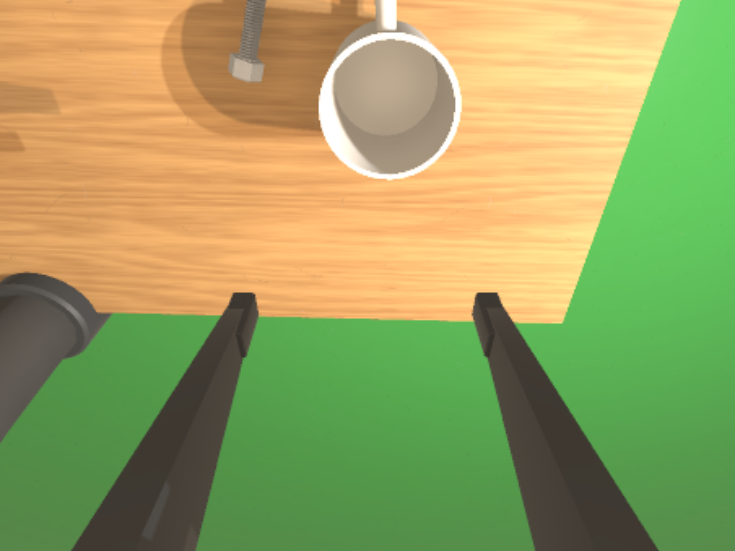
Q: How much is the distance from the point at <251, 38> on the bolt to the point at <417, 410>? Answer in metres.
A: 1.762 meters.
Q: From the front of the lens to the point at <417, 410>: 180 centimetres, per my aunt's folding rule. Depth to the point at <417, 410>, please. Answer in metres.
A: 1.8 meters.
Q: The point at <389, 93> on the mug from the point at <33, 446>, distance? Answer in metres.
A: 2.428 meters.
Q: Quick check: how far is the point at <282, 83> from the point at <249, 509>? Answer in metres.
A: 2.461 meters.
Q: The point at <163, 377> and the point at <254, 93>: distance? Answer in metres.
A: 1.668 meters.
